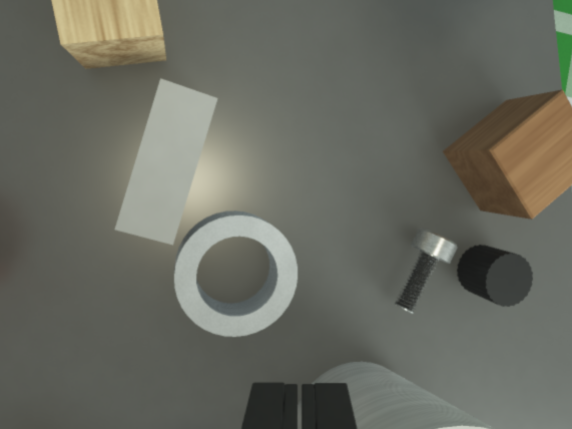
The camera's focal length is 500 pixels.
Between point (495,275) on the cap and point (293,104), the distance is 116 mm.
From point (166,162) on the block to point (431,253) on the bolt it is 117 mm.
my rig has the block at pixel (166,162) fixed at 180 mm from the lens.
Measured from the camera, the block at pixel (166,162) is 180 mm away.
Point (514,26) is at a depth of 229 mm.
